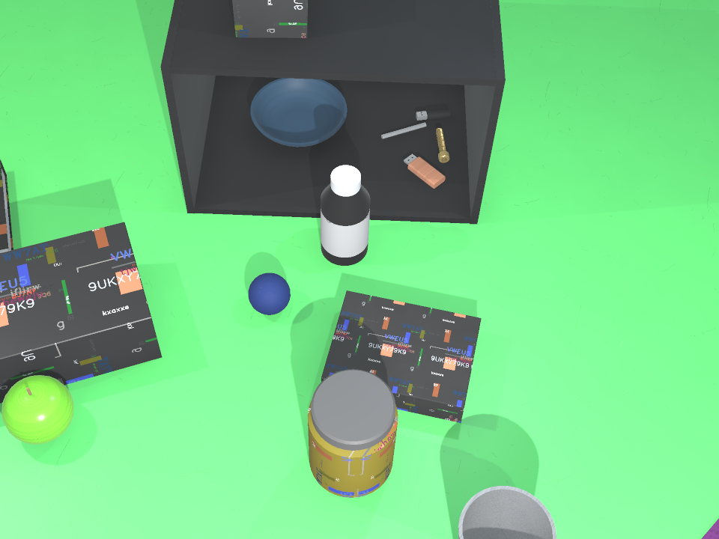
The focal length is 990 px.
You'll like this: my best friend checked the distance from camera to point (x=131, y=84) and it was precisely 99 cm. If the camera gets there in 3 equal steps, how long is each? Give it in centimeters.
33
